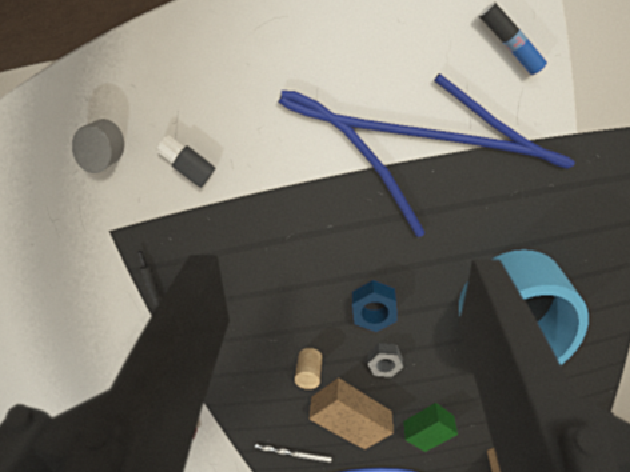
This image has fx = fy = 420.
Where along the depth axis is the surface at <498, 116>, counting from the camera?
Approximately 24.5 cm.

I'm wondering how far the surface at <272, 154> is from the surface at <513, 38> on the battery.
Approximately 16.9 cm.

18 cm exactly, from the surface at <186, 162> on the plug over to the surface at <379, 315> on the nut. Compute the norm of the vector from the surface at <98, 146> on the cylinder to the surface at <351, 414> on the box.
Approximately 29.3 cm.

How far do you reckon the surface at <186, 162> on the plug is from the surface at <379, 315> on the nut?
18 cm.

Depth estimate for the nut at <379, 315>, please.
Approximately 31.4 cm.

